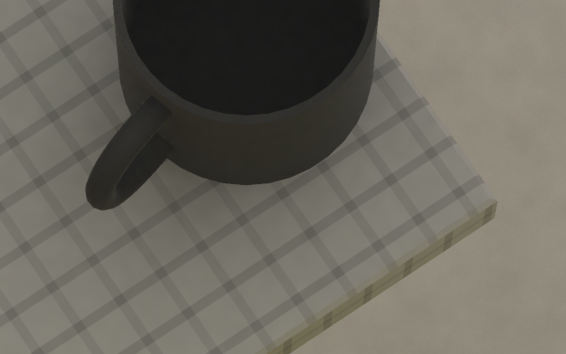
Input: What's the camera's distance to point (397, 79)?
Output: 5.6 feet.
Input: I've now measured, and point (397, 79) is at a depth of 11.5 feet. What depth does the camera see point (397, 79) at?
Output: 11.5 feet.
